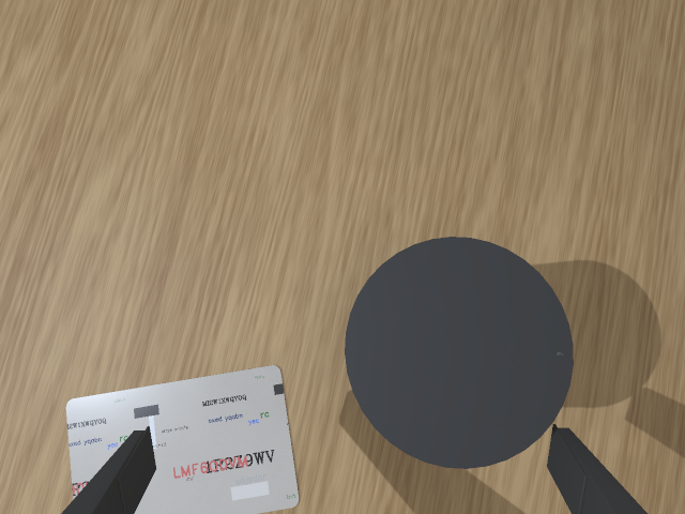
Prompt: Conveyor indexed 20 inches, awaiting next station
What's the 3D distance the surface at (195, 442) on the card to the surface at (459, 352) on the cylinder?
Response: about 5 inches

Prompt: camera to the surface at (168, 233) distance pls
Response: about 8.2 inches

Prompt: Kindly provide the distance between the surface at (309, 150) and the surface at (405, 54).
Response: about 2.4 inches

